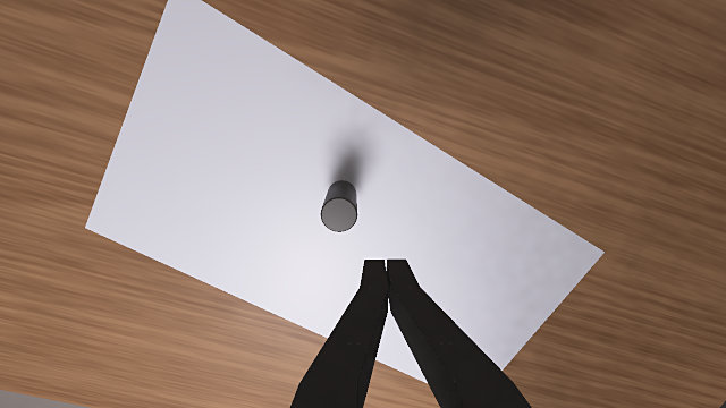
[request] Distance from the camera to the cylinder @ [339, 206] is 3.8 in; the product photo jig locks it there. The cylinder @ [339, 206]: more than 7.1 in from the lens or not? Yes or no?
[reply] No.
